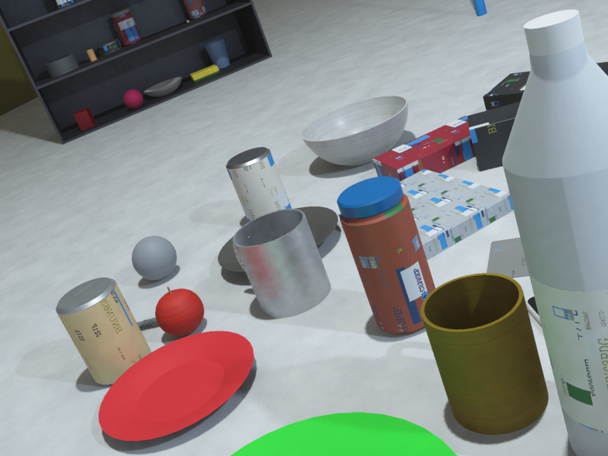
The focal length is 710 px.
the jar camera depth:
68.1 centimetres
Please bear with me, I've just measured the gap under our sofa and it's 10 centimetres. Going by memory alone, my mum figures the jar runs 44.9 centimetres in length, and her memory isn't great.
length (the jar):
16.2 centimetres
